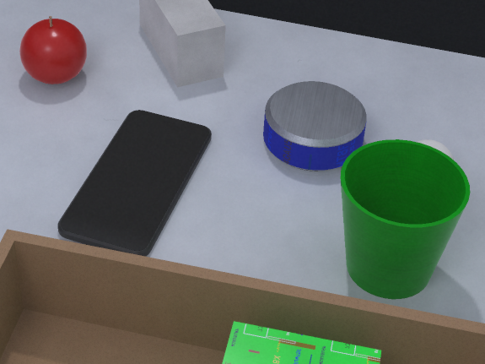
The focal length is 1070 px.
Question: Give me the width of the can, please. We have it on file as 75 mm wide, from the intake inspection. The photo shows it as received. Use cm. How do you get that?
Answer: Physical span ≈ 7.5 cm (your figure)
No estimate is needed, so the answer is 7.5 cm.
